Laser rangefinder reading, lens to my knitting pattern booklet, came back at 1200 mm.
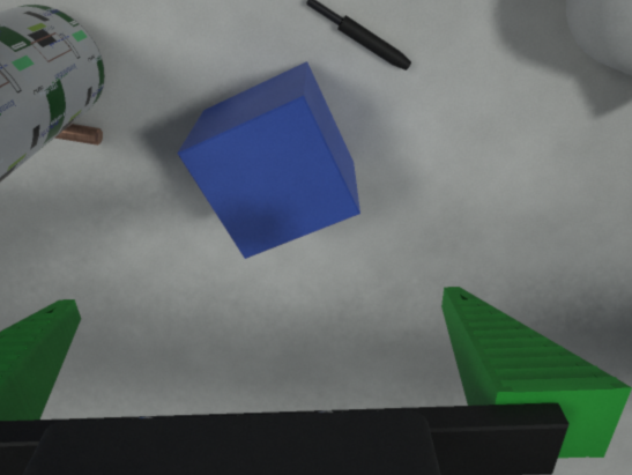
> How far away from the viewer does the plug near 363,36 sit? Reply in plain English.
Measured from the camera, the plug near 363,36 is 235 mm away.
